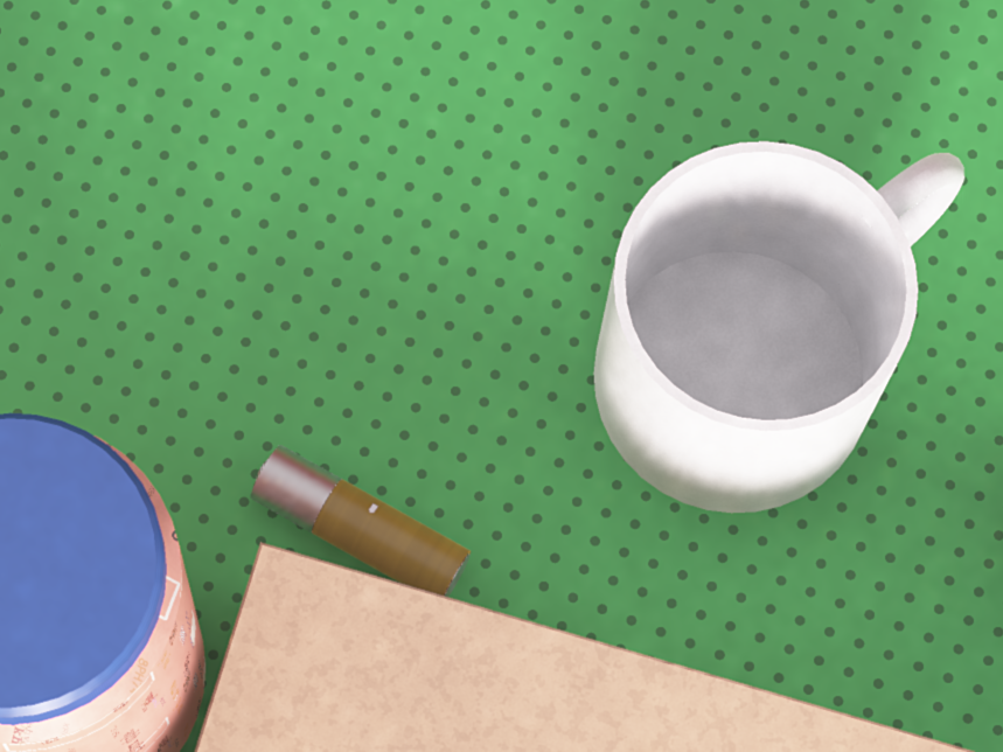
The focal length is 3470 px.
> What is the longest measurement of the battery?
6.6 cm
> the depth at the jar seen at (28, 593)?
87.2 cm
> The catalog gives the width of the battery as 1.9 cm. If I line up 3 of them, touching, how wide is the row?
5.7 cm
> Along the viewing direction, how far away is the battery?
108.5 cm
